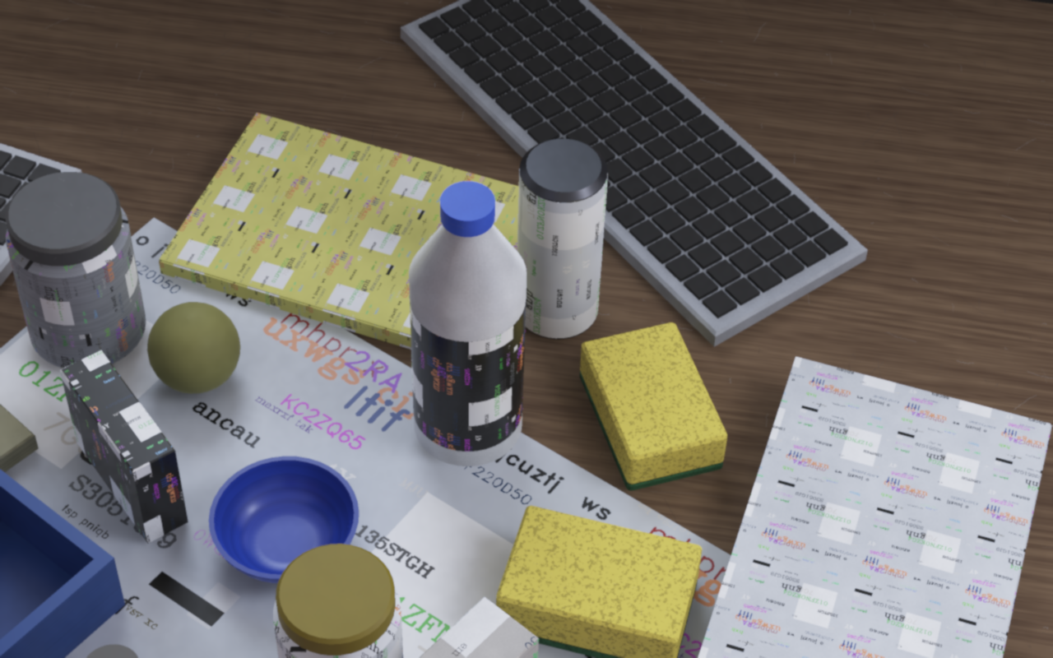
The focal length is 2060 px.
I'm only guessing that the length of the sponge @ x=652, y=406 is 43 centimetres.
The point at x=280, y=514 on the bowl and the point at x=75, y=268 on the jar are 19 centimetres apart.
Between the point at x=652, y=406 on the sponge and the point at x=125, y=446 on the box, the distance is 31 centimetres.
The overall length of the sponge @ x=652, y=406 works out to 10 centimetres.
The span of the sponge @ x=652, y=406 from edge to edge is 7 centimetres.
